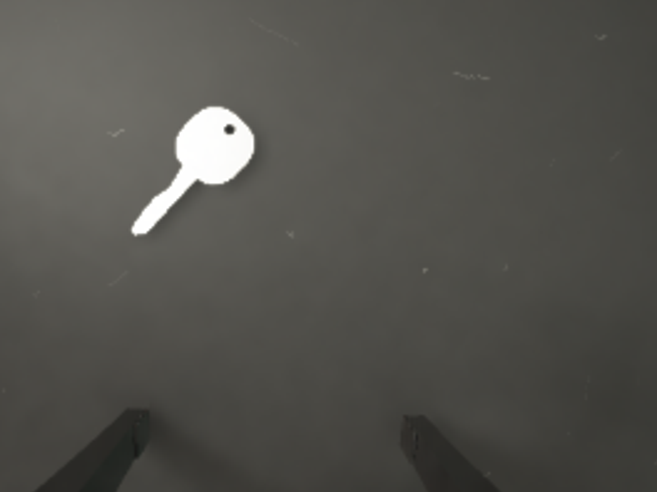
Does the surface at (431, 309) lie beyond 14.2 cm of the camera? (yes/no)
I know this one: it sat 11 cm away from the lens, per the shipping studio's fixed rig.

no

